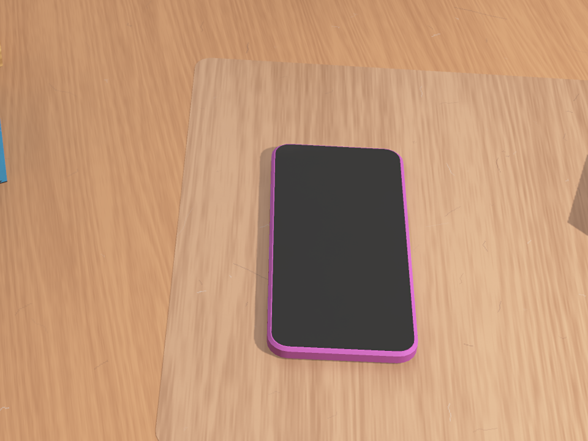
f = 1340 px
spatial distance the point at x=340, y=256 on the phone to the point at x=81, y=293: 13.5 cm
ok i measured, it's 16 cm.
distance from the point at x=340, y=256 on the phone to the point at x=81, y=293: 16 cm
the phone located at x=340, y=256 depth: 83.1 cm
